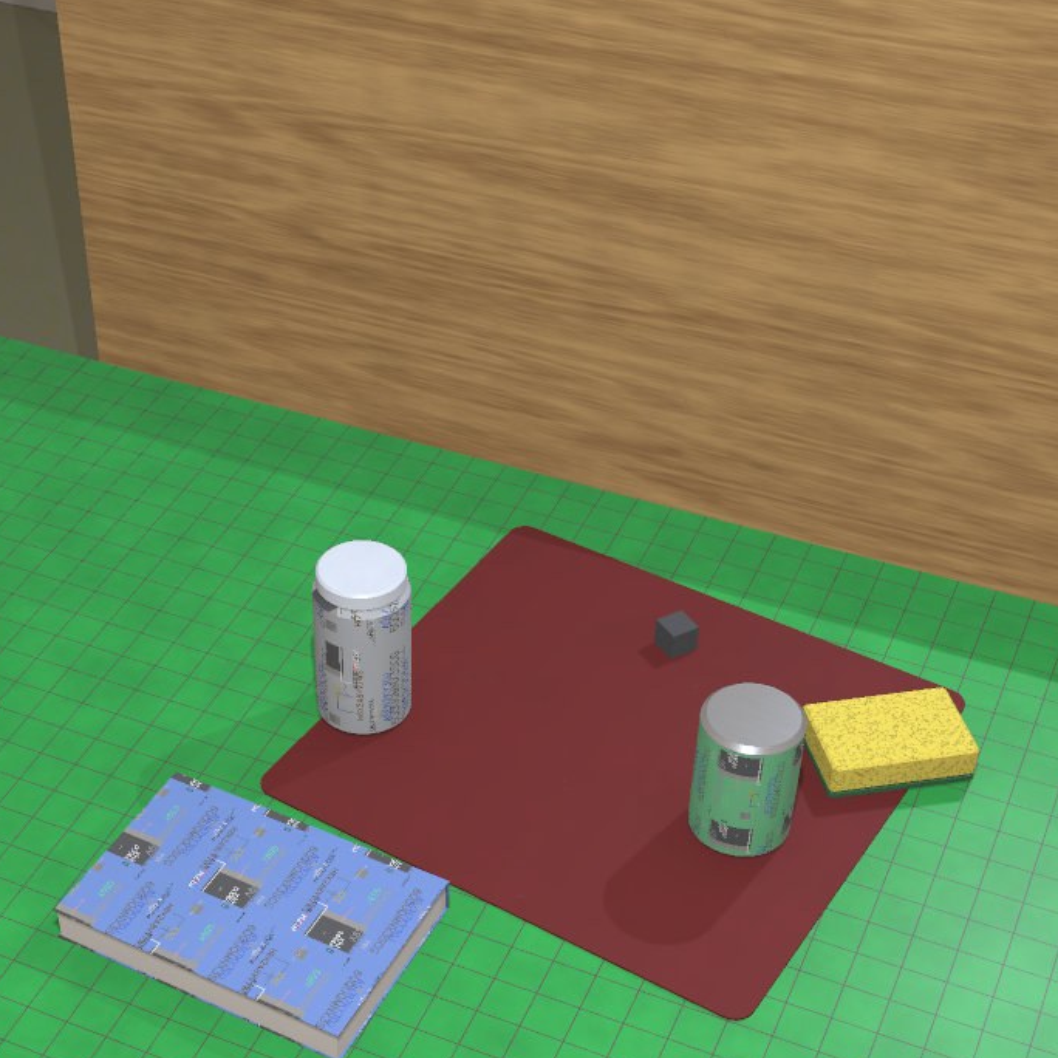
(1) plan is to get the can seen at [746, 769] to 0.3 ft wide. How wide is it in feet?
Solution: Roughly 0.2 ft
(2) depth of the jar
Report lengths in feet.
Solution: Roughly 5.1 ft
